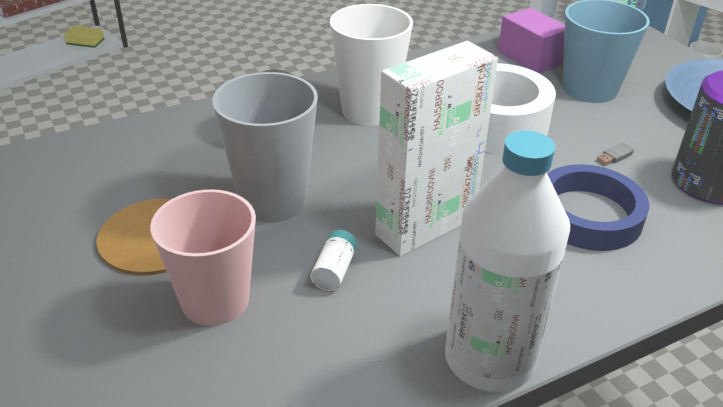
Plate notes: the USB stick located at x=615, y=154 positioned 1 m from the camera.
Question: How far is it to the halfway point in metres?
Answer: 0.5 m

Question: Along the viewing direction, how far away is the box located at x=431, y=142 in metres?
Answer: 0.775 m

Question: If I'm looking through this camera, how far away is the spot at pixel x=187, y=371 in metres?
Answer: 0.716 m

